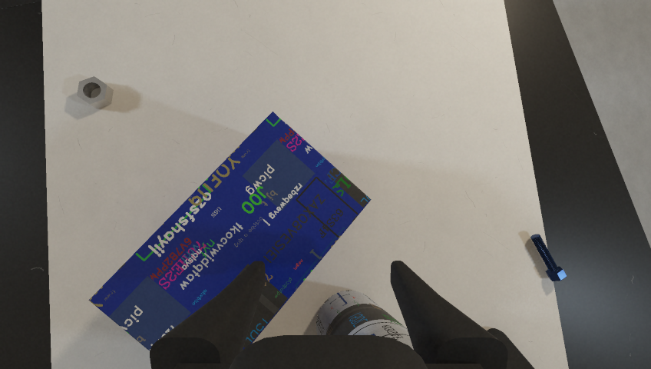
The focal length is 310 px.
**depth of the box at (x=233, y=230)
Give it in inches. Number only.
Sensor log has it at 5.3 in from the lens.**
5.3

